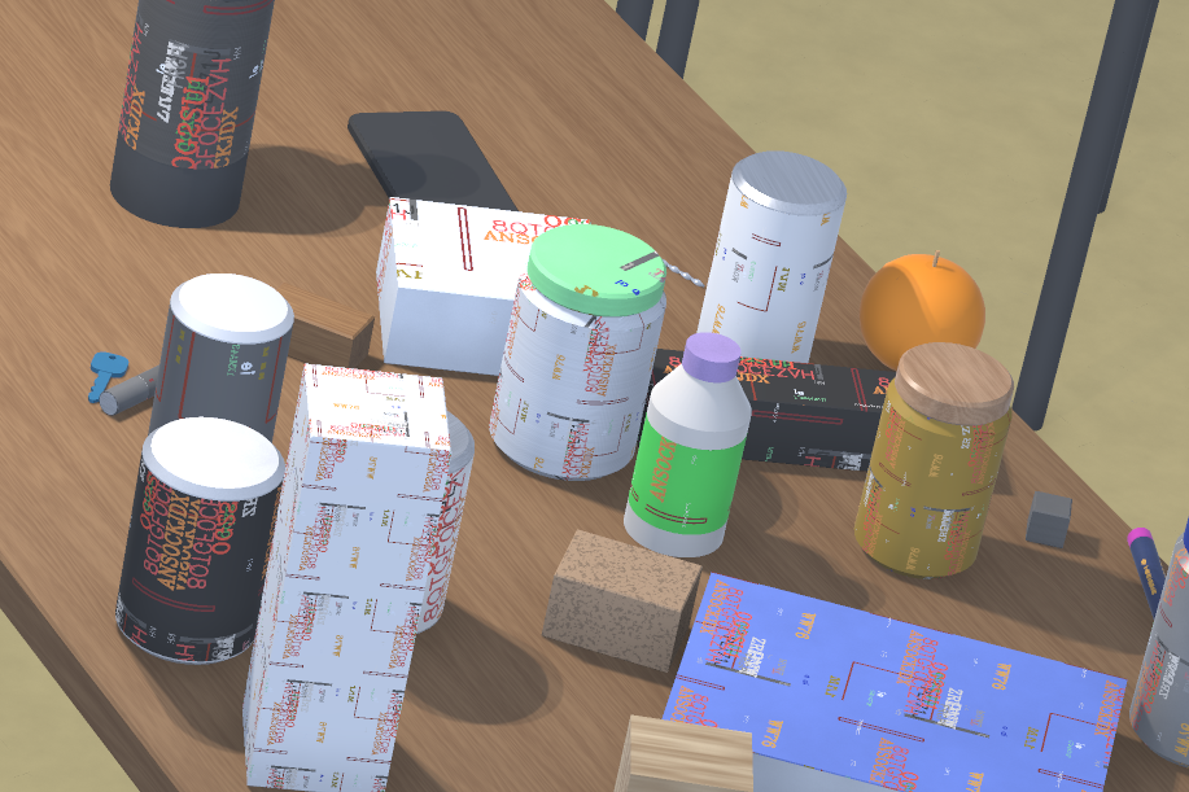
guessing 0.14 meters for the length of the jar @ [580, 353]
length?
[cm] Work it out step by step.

Distance from the camera ≈ 343.9 cm
Opposite edges: (555, 477), (605, 226)
Size in pixels = √((605 - 555)² + (477 - 226)²) = 256 px
Focal length ≈ 6270 px
Actual size = distance from the camera · size in pixels / focal length = 343.9 · 256 / 6270 = 14.0 cm
